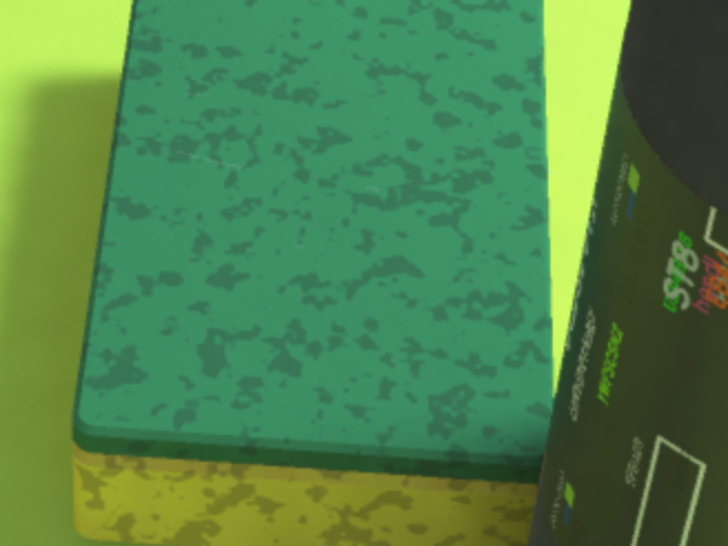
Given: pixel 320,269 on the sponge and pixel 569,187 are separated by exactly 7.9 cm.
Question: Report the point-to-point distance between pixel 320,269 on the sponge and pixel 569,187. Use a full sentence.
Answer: The distance from pixel 320,269 on the sponge to pixel 569,187 is 7.9 cm.

